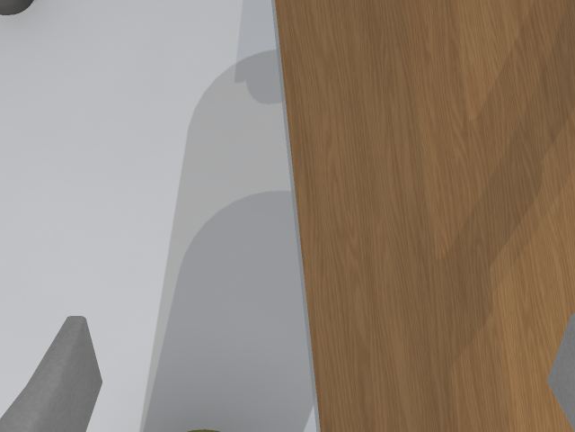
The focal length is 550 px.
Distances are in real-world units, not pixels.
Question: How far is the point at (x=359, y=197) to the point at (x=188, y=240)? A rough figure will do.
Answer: My estimate is 33 inches.

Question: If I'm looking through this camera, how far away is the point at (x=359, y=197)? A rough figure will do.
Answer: Looks like 41 inches.

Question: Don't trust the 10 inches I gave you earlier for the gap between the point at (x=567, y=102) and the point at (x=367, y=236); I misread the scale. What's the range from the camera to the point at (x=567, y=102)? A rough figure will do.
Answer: About 44 inches.

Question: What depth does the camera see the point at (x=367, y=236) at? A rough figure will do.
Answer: Close to 40 inches.

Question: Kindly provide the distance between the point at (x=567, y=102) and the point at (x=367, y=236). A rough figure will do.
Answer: Around 19 inches, point to point.

